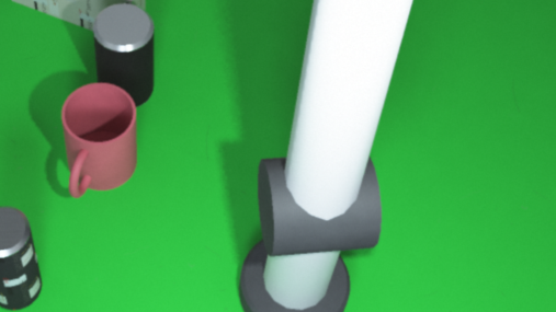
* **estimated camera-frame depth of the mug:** 1142 millimetres
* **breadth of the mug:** 74 millimetres
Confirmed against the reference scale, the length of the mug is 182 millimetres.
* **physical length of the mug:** 182 millimetres
